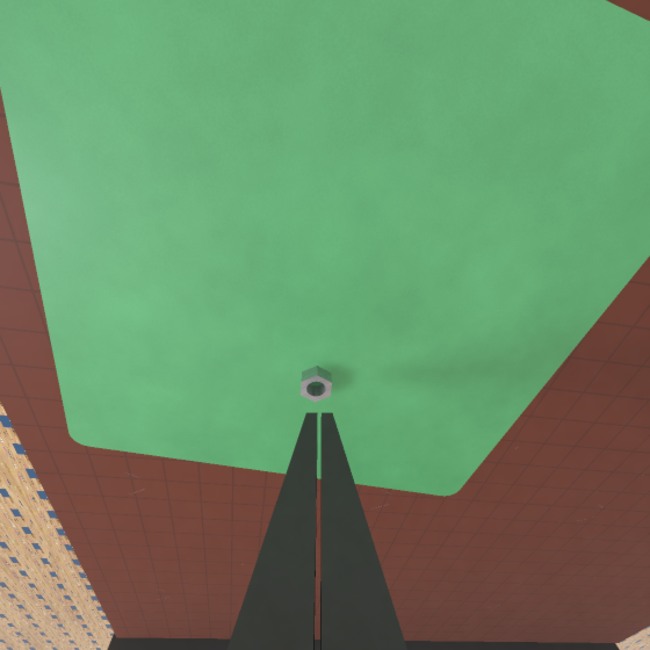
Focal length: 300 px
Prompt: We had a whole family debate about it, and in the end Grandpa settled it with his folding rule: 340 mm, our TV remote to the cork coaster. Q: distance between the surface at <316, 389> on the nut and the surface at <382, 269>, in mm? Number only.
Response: 89

